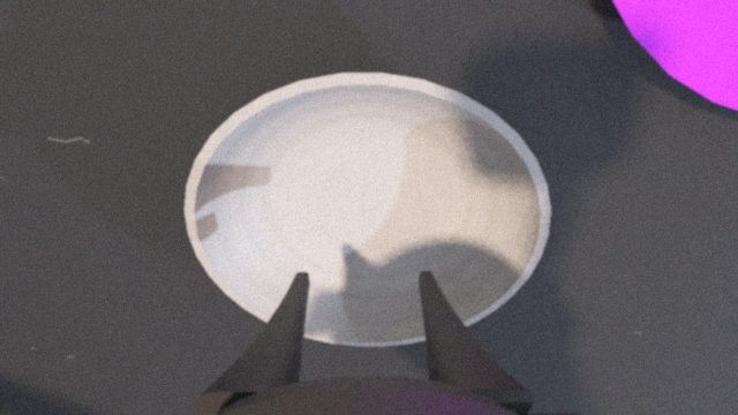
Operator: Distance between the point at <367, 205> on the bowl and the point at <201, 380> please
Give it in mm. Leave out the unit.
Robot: 173
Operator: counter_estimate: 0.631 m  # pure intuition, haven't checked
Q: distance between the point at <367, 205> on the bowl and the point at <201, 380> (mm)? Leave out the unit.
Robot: 173
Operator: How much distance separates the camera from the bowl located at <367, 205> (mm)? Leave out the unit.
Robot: 159
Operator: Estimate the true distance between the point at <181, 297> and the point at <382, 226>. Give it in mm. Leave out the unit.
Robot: 109
